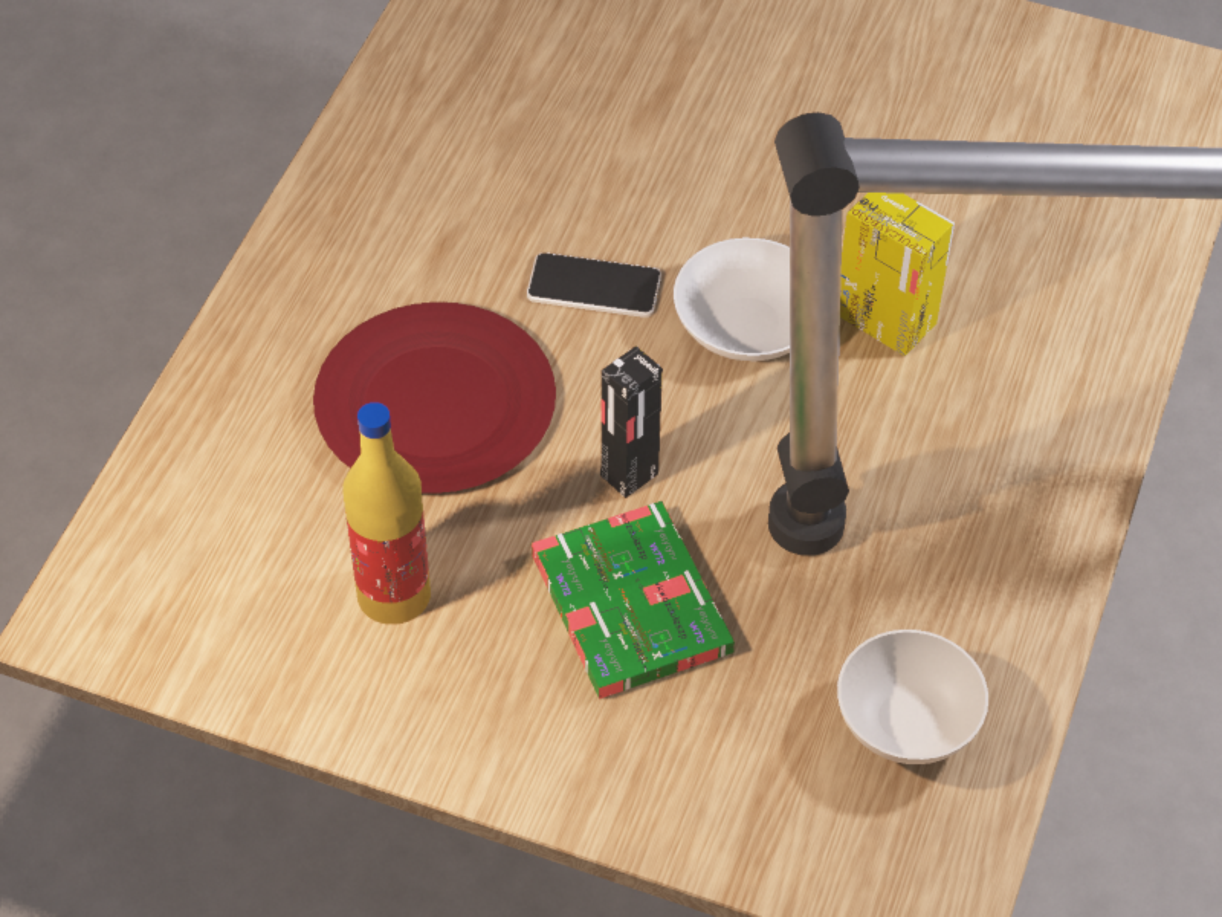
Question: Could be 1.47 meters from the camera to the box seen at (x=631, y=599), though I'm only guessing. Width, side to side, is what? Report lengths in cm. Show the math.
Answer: Depth: about 253.1 cm
Edges: (567, 628), (696, 568)
Apparent size = sqrt((696 - 567)^2 + (628 - 568)^2) = 142 px
Focal length: about 2490 px
True size = depth * apparent size / focal length = 253.1 * 142 / 2490 = 14.4 cm
